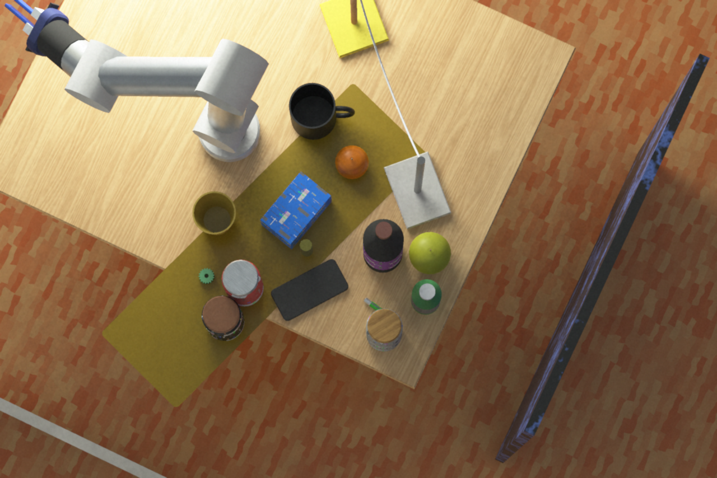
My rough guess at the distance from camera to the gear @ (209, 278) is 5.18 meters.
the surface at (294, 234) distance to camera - 4.41 meters
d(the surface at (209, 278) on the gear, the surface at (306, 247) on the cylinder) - 0.2 meters
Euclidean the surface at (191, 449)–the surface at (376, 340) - 0.93 meters
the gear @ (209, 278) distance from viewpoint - 4.45 meters
